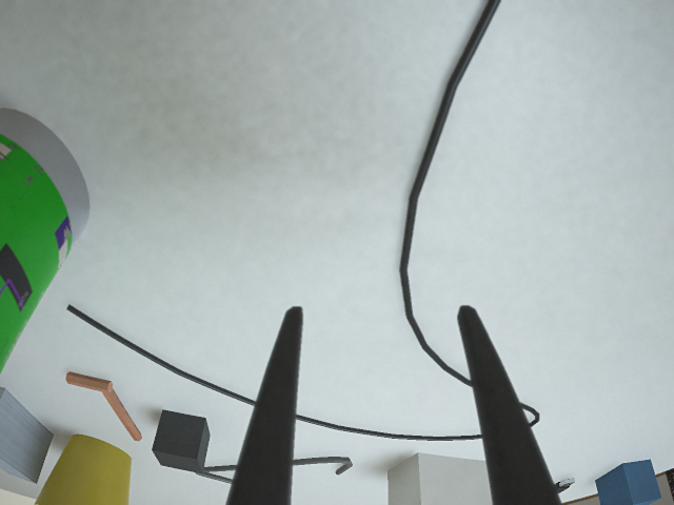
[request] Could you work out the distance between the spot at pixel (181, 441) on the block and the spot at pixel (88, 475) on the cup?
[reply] Around 131 millimeters
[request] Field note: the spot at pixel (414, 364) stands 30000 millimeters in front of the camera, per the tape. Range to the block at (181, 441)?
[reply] Around 237 millimeters
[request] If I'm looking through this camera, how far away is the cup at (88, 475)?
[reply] Around 278 millimeters
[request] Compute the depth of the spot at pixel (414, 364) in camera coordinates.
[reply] About 200 millimeters, going by the photo. Is 30000 millimeters a typo?
